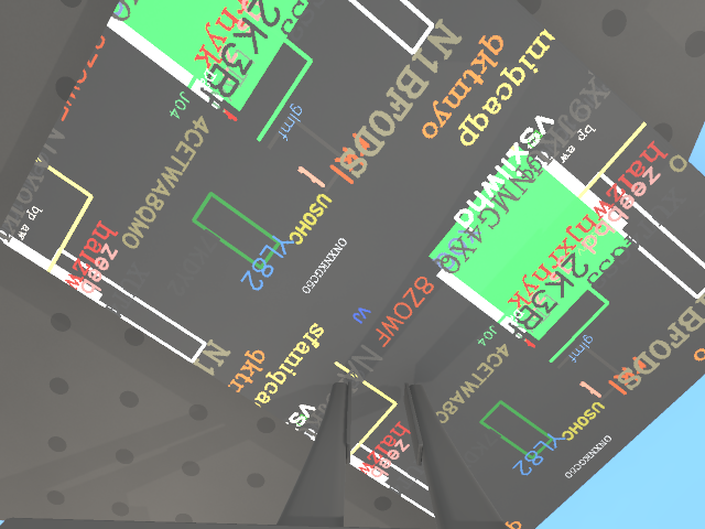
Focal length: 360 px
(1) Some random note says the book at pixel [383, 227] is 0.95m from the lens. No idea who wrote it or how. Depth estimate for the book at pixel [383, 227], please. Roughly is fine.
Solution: 0.12m
